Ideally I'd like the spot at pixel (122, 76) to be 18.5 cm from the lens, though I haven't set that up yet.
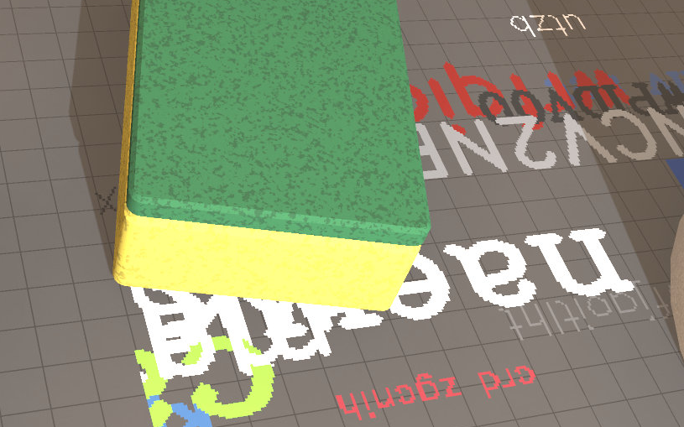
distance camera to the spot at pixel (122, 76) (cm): 29.1
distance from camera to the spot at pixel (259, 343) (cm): 25.1
